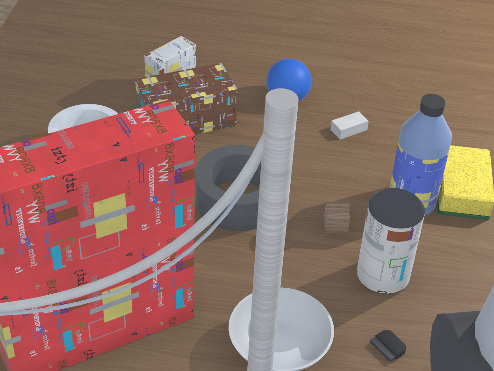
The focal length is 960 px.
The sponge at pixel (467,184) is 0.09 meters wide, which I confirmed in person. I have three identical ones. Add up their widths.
0.27 meters
